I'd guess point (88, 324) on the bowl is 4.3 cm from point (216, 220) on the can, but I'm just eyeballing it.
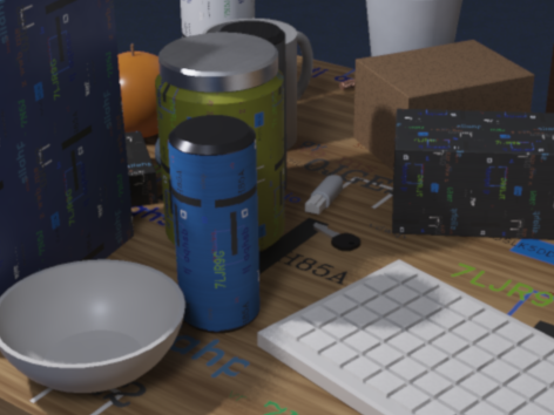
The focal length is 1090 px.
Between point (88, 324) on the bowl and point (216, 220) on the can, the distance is 11.6 cm.
